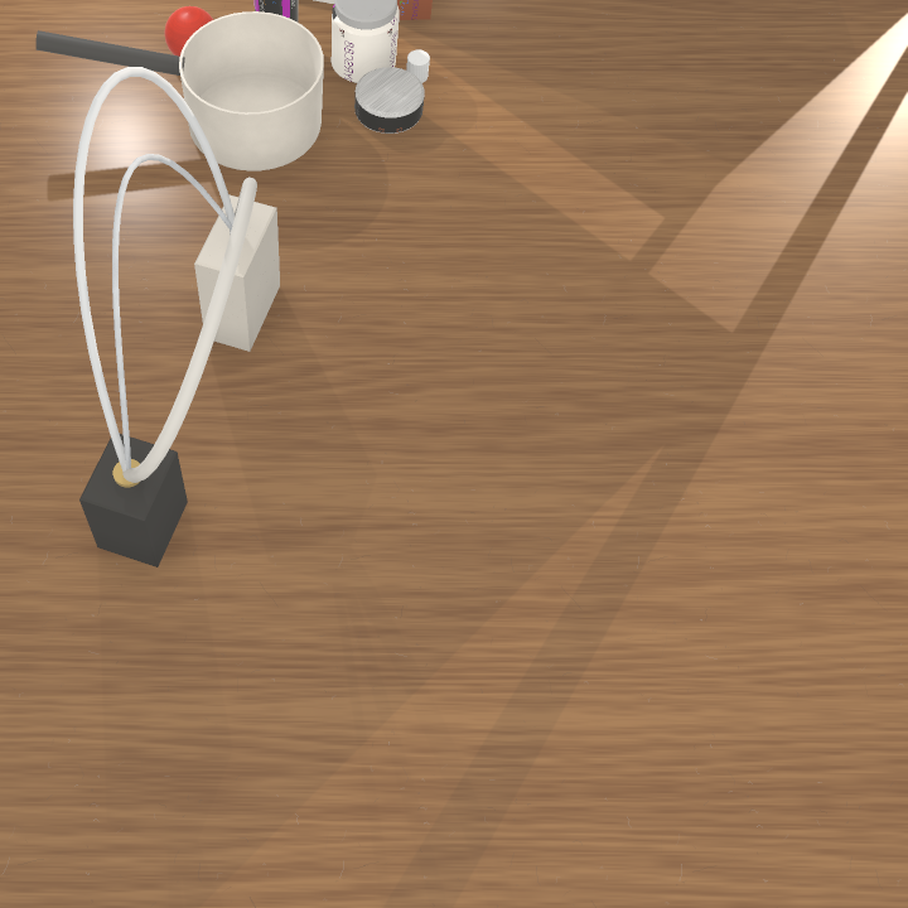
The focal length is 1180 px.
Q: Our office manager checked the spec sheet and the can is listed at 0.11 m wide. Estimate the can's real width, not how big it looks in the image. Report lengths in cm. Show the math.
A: Actual size = 11.0 cm (as stated)
No estimate is needed, so the answer is 11.0 cm.
